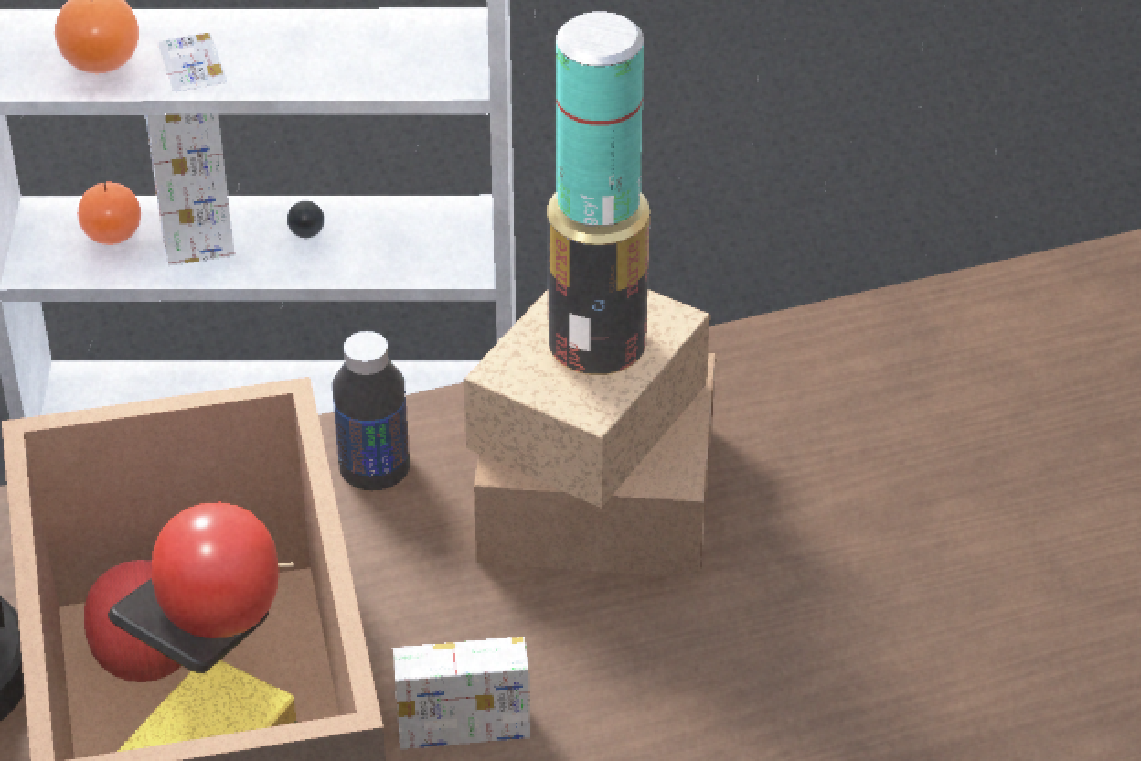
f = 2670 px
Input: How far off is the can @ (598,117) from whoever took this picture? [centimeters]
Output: Roughly 163 cm
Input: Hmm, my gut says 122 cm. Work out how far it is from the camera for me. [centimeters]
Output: Roughly 163 cm
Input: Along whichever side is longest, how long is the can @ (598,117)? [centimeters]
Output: Roughly 14 cm
